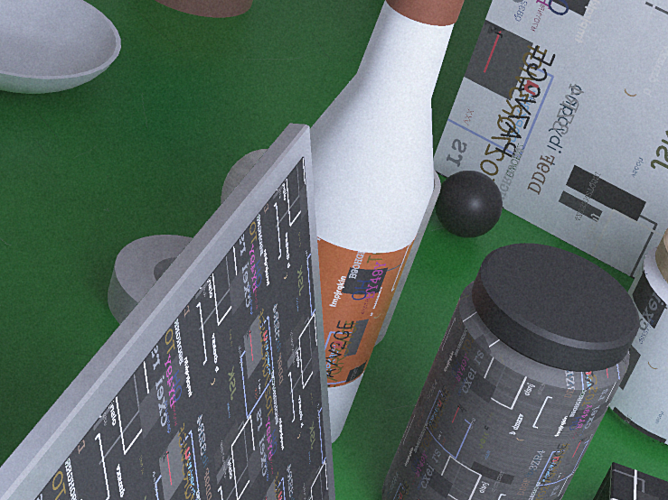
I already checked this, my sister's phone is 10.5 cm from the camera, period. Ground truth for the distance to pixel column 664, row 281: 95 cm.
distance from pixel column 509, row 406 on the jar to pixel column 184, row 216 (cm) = 37.6
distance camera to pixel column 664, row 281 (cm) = 95
